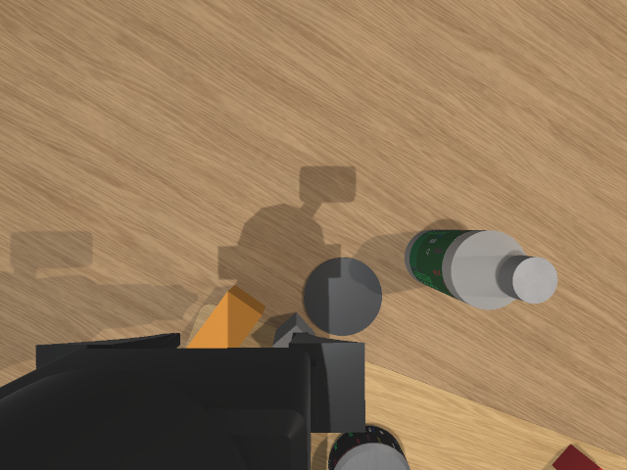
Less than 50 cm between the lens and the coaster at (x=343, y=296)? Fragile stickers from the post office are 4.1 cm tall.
yes

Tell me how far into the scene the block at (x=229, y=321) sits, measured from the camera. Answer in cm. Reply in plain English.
Around 28.1 cm.

